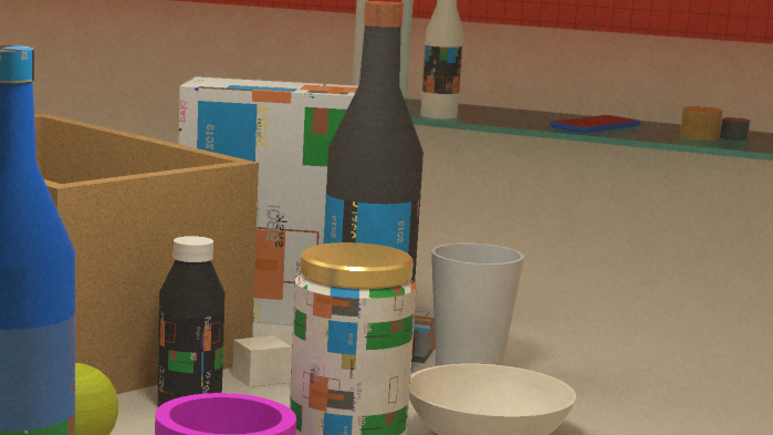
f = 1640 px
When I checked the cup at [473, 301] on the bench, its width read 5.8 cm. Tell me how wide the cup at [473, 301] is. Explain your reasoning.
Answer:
Physical size ≈ 5.8 cm (your figure)
No estimate is needed, so the answer is 5.8 cm.
